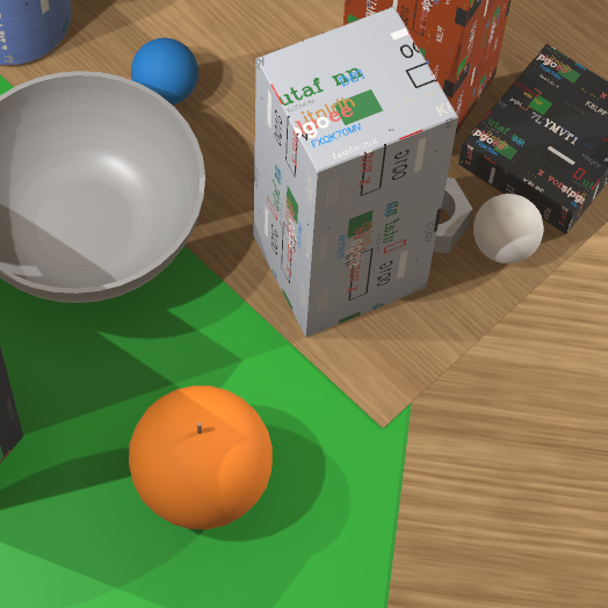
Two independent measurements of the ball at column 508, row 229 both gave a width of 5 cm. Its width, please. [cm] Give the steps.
Real size = 5.0 cm (from the question)
No estimate is needed, so the answer is 5.0 cm.
